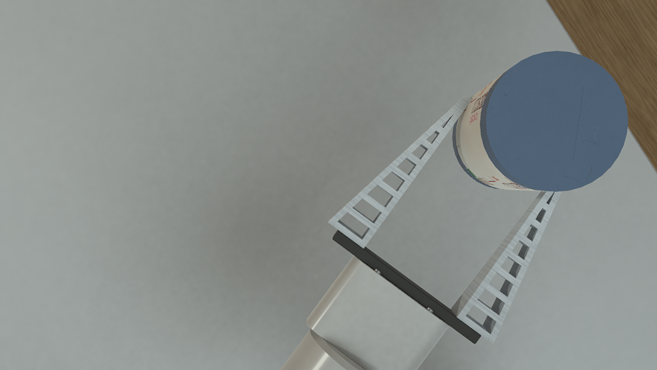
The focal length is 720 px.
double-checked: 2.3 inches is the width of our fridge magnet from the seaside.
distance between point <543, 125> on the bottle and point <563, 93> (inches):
0.6
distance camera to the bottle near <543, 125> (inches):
12.2
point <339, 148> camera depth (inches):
24.2
